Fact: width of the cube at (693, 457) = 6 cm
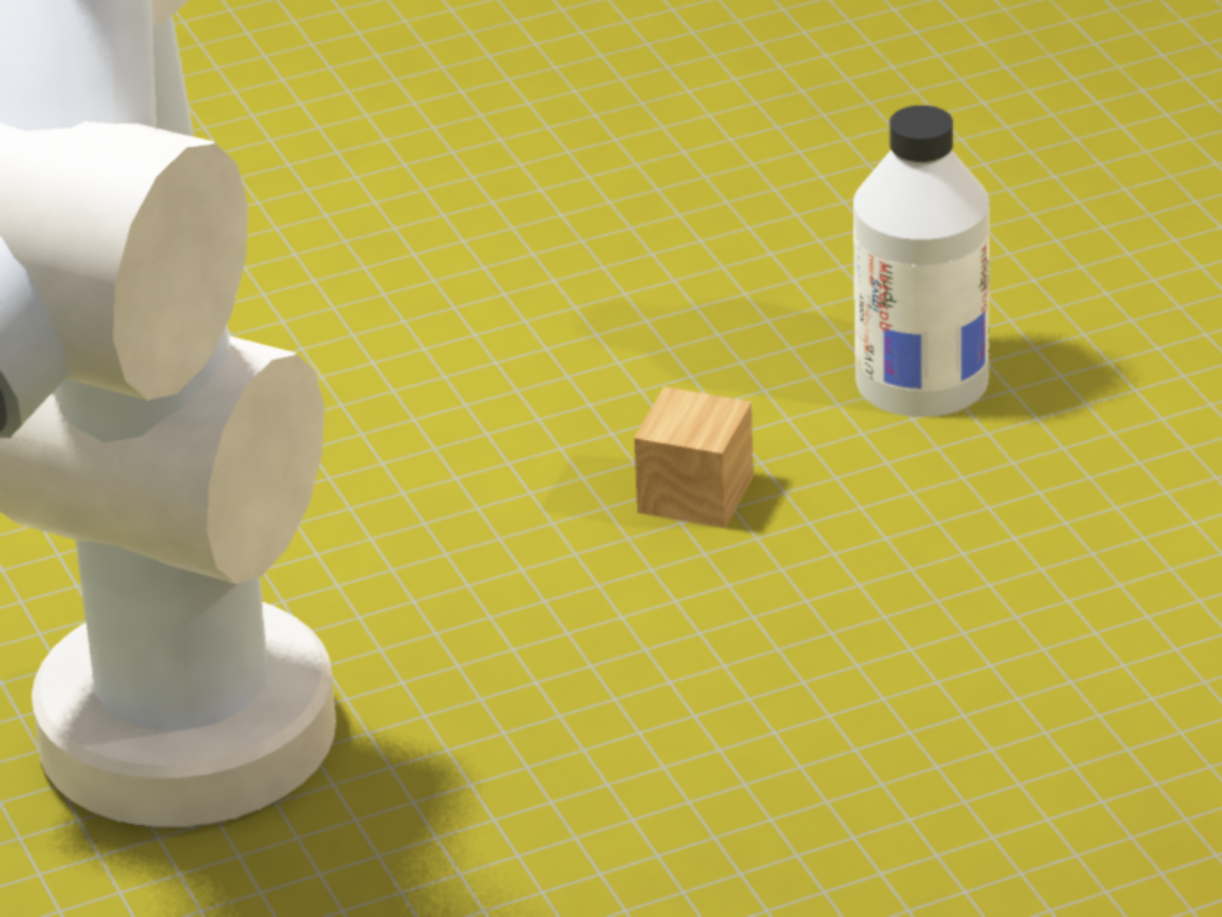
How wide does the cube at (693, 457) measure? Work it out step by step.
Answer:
Physical size: about 6.0 cm (given)
Answer: 6.0 cm
